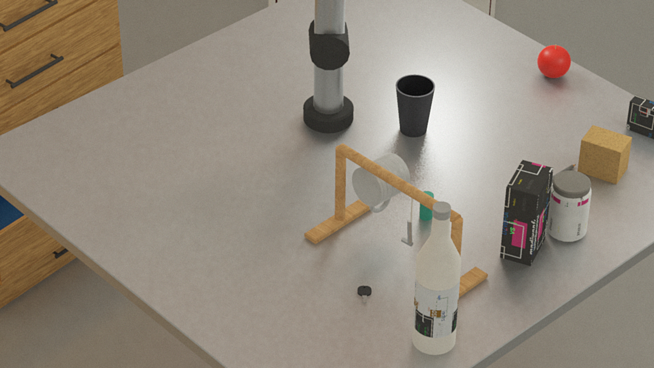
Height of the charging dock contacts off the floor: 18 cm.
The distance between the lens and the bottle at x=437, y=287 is 292 cm.
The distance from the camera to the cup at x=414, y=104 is 344 cm.
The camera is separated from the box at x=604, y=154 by 337 cm.
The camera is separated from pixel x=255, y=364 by 299 cm.
